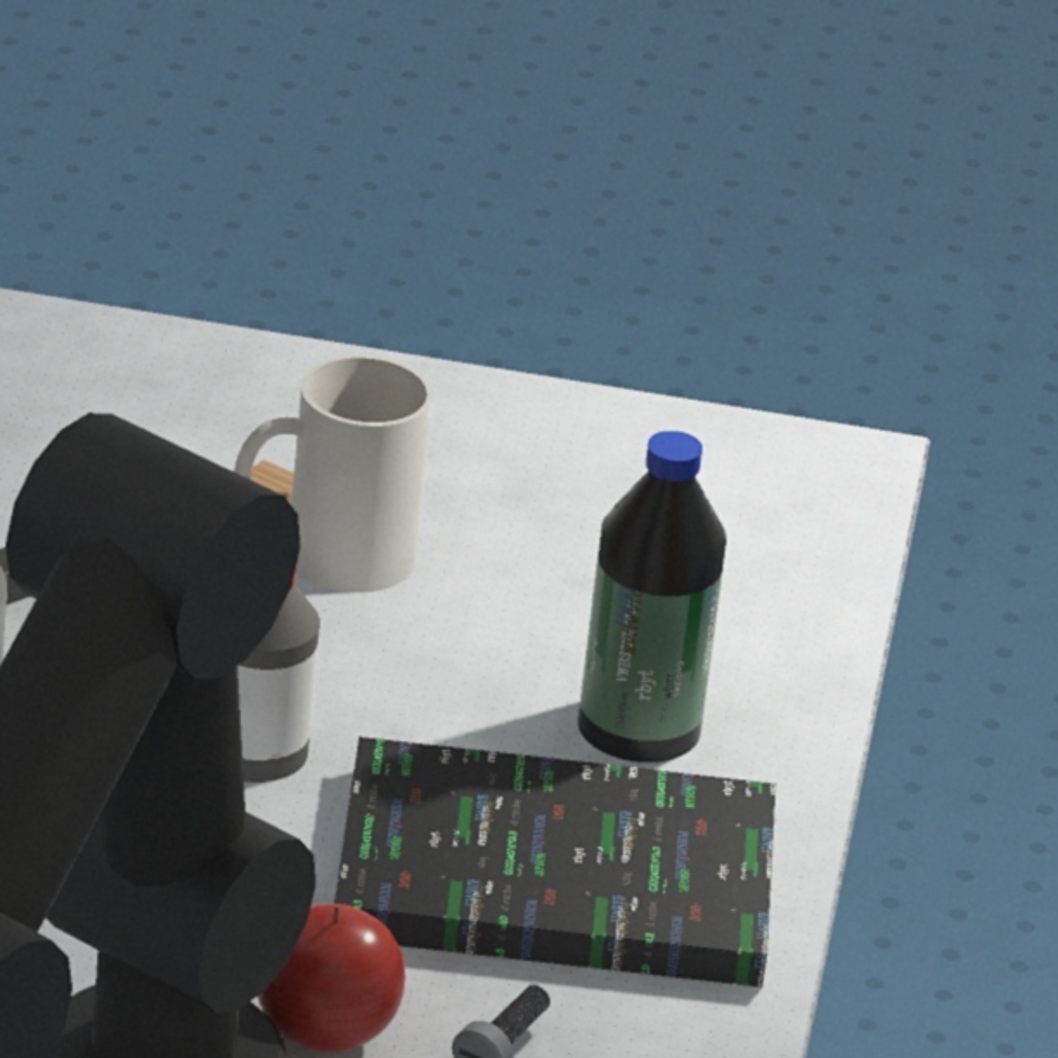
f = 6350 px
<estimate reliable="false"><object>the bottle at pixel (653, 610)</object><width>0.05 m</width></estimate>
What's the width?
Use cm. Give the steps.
Depth ~ 340.8 cm
Opposite edges: (594, 588), (718, 604)
Size in the image = sqrt((718 - 594)**2 + (604 - 588)**2) = 125 px
True size = depth * size in the image / focal length = 340.8 * 125 / 6350 = 6.7 cm
